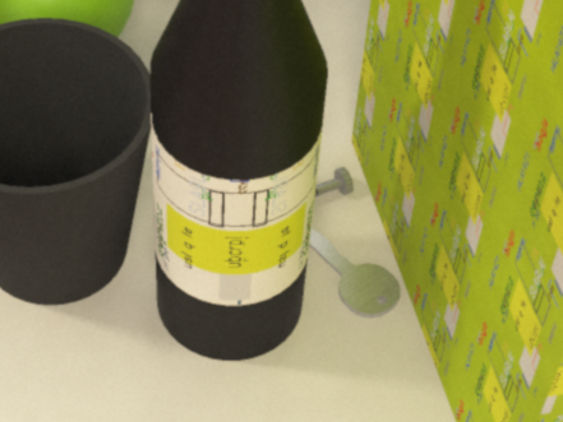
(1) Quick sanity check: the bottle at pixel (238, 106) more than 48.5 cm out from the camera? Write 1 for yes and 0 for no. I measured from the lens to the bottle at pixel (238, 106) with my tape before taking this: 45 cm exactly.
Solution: 0
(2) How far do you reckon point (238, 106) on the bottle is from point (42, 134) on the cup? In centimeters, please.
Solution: 16.1 cm
